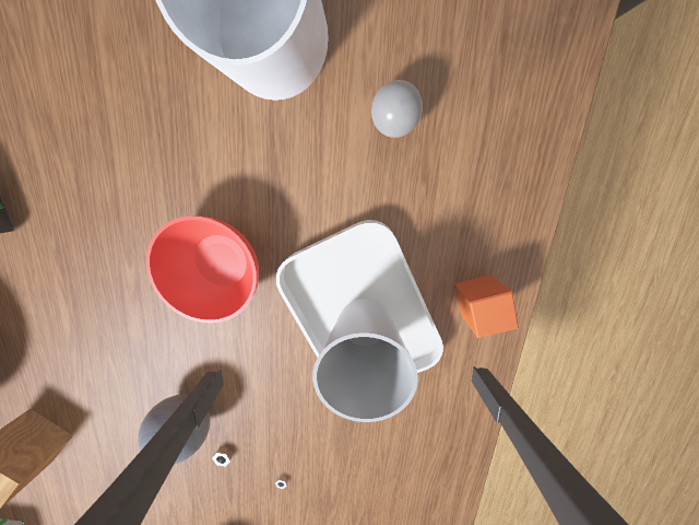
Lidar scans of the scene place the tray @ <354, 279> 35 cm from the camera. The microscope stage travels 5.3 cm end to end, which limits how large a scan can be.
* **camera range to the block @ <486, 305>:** 29.5 cm.
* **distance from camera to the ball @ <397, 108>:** 25.6 cm.
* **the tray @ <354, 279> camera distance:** 35 cm.
